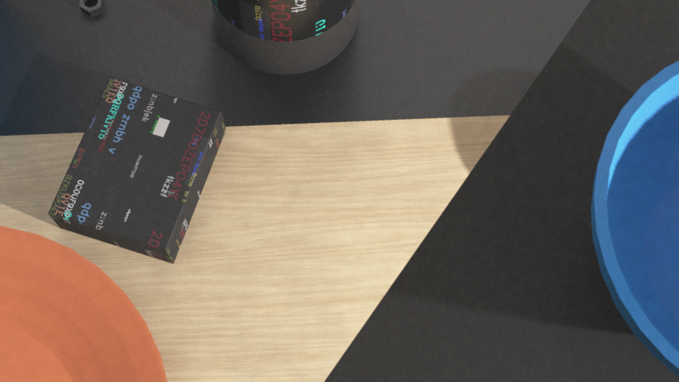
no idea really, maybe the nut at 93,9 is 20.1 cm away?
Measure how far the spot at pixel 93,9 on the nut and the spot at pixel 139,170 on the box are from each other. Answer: 12 cm
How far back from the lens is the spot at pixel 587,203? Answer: 25.9 cm
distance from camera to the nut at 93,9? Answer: 55.9 cm
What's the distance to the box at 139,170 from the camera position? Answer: 50.3 cm
